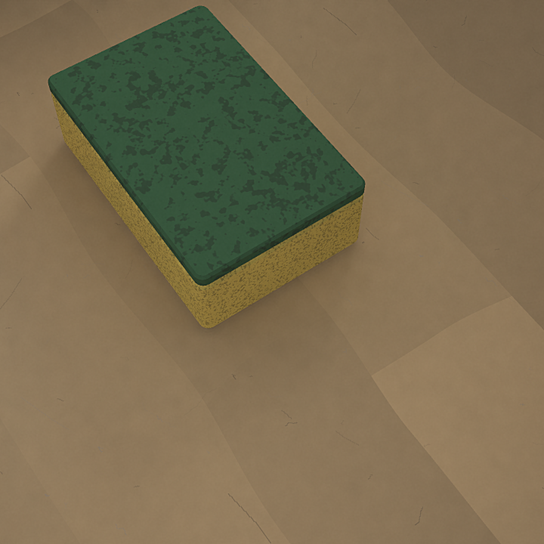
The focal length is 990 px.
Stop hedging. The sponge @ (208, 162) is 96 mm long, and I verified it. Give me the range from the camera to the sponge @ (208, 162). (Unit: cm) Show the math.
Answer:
Physical size ≈ 9.6 cm, as given
Endpoints: (125, 40), (299, 275)
Size in pixels = √((299 − 125)² + (275 − 40)²) = 292 px
Distance from the camera = focal length × physical size / size in pixels = 990 × 9.6 / 292 = 32.5 cm
